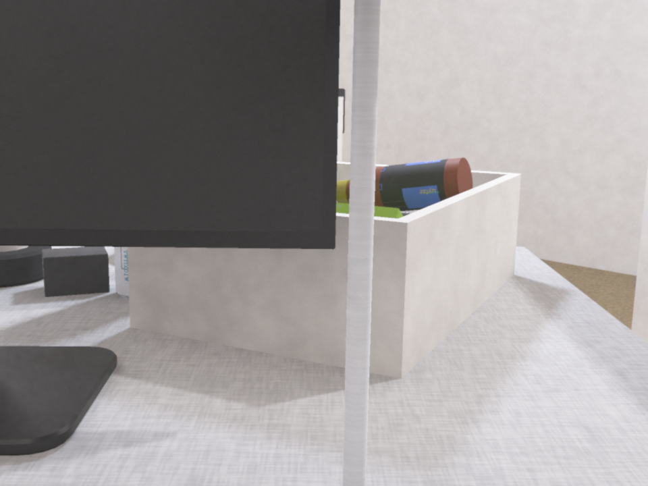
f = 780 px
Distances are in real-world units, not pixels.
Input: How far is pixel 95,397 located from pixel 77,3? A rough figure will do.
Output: 0.26 metres.
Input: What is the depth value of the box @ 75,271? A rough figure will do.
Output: 0.8 metres.
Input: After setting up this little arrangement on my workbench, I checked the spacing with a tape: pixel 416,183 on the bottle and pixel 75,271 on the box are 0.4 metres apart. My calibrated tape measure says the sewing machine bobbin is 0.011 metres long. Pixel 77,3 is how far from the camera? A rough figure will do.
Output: 0.53 metres.
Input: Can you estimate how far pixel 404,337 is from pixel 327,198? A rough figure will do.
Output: 0.15 metres.
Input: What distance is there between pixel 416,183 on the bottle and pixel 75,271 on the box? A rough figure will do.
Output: 0.4 metres.
